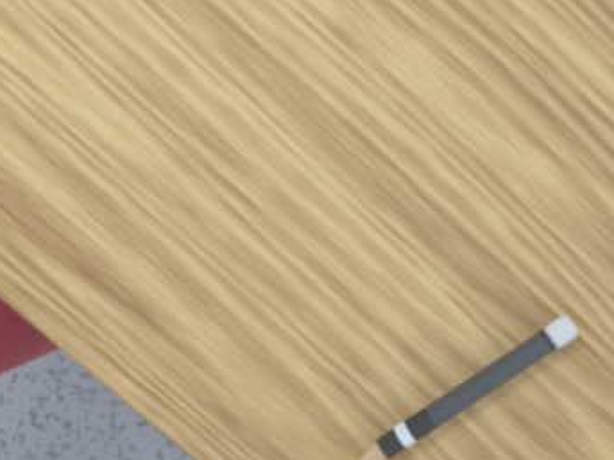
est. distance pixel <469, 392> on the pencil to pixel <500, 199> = 72 mm
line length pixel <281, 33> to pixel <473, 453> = 169 mm
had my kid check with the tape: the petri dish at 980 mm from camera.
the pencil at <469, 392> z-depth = 275 mm
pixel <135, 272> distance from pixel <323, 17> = 114 mm
